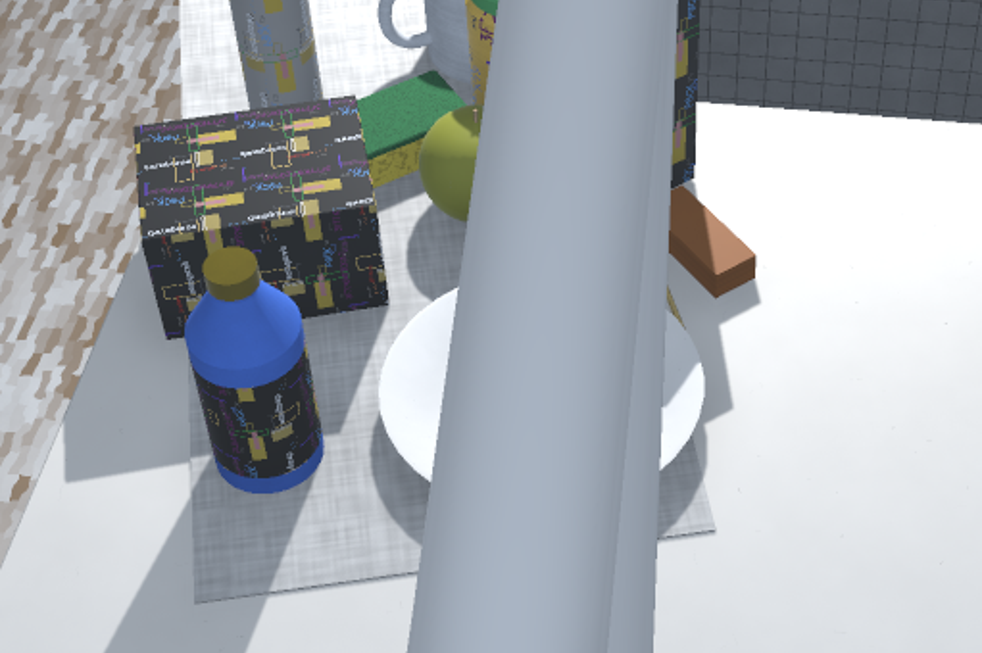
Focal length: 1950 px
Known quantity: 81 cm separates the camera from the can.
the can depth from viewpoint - 81 cm
